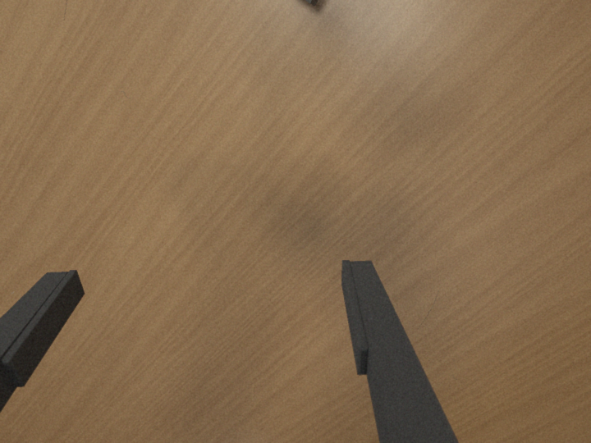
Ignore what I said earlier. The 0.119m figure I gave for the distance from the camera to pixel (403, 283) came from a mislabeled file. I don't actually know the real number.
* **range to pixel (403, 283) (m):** 0.308
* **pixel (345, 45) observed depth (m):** 0.249
